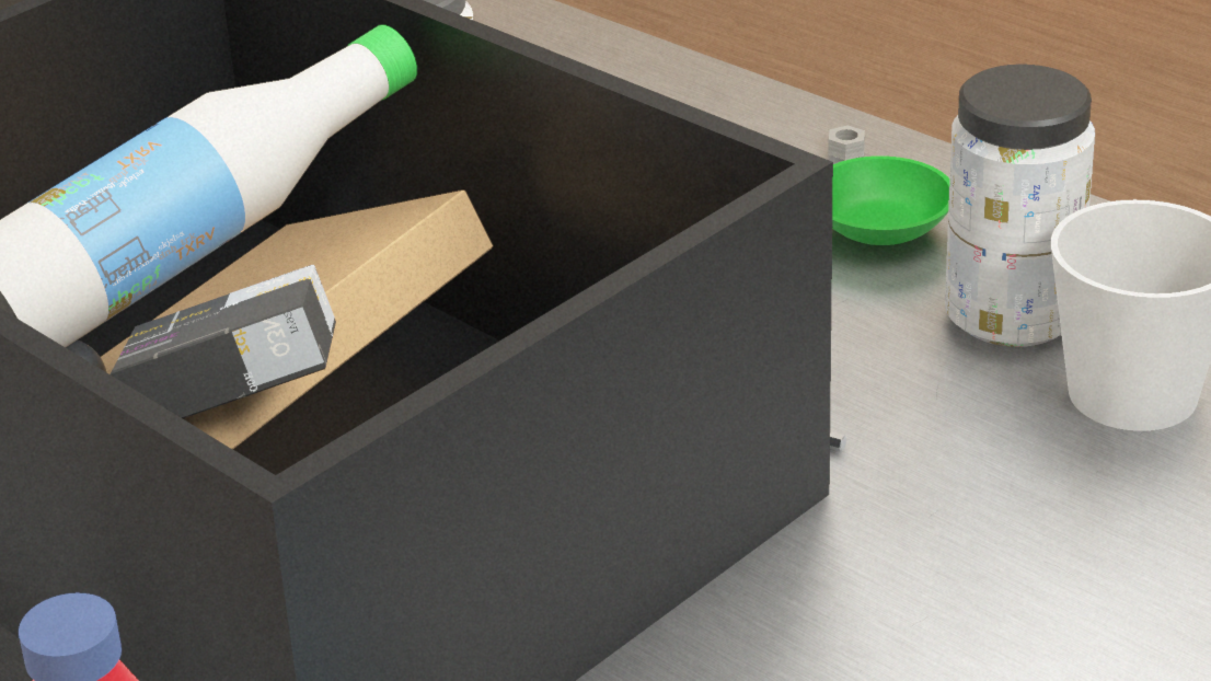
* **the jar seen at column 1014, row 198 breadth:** 61 mm
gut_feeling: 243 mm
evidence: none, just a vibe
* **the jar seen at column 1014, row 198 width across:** 61 mm
